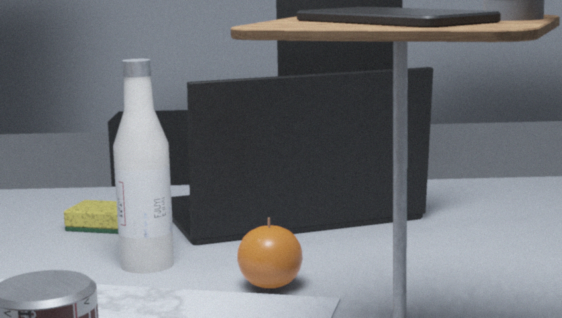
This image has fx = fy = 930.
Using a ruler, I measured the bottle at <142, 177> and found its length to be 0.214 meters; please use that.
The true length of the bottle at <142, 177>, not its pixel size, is 0.214 meters.
